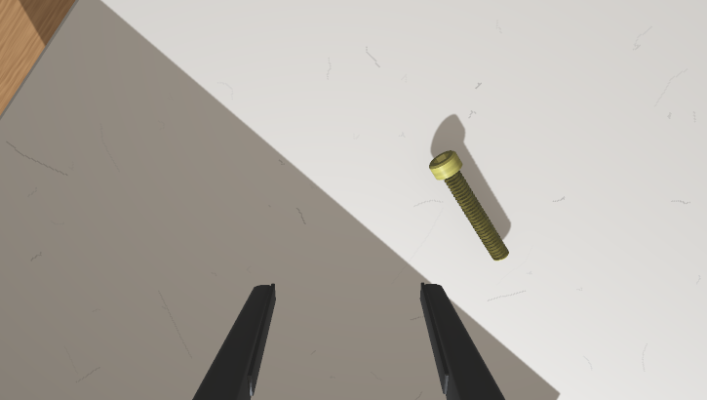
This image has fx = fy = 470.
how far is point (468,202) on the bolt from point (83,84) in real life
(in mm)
About 203 millimeters.

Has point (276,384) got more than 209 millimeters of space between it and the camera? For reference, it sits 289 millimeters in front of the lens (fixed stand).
Yes.

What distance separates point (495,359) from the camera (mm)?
About 281 millimeters.

